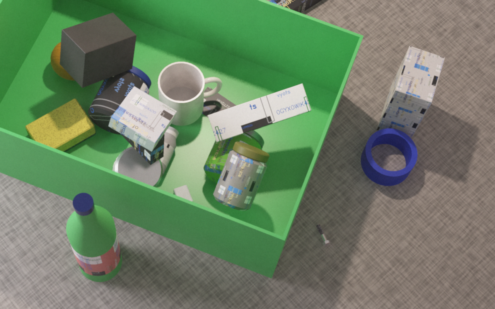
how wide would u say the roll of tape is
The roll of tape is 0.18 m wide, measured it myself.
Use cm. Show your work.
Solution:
Physical span ≈ 18.0 cm (your figure)
Answer: 18.0 cm
